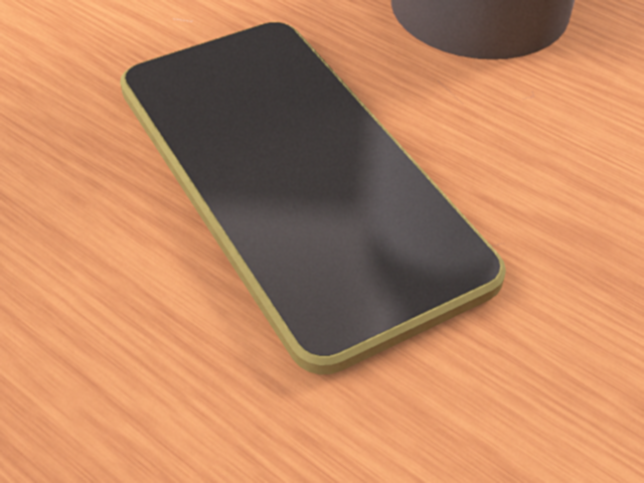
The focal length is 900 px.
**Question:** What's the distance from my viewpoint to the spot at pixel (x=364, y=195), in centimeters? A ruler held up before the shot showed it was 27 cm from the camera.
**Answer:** 27 cm

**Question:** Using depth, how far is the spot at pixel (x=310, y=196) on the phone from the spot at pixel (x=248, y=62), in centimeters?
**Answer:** ~6.7 cm

